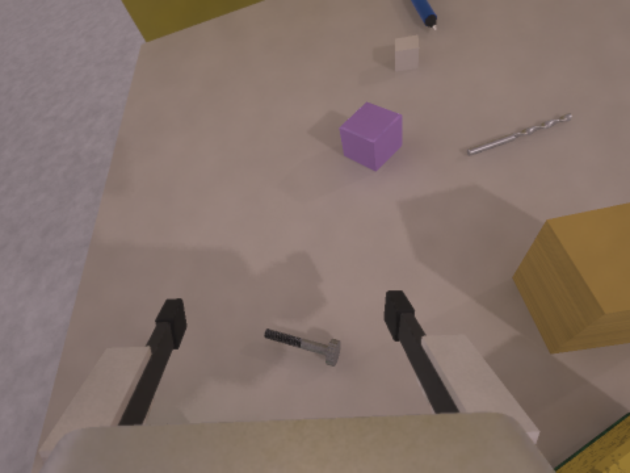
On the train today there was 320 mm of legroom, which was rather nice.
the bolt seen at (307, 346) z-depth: 199 mm
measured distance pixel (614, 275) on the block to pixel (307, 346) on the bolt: 137 mm
